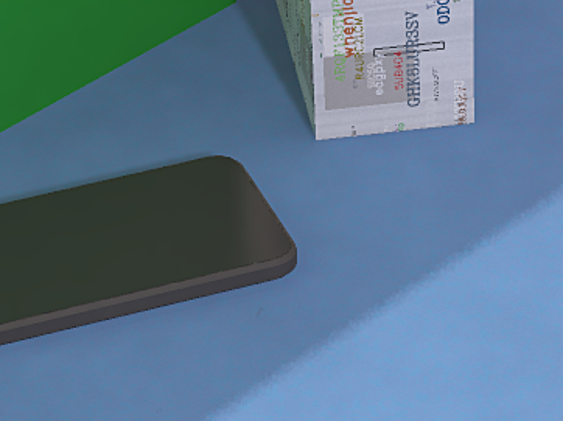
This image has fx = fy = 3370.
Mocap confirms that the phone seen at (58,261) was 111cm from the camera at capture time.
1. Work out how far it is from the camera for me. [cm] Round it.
111
